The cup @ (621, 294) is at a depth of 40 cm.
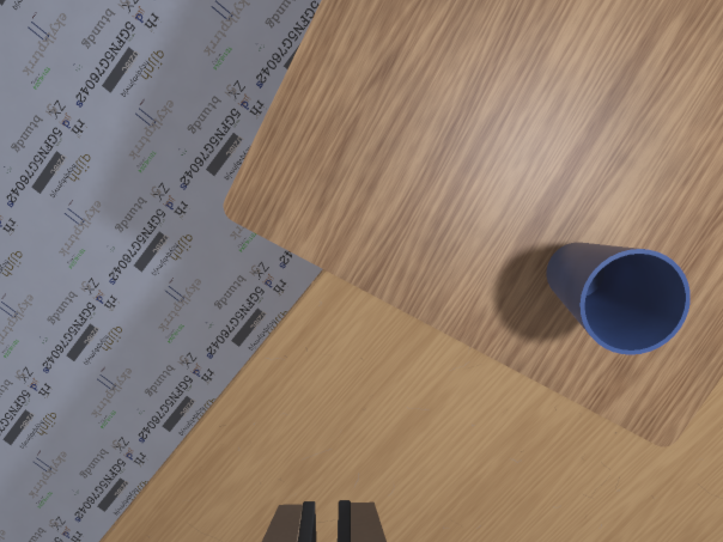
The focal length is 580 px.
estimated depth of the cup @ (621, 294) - 40 cm
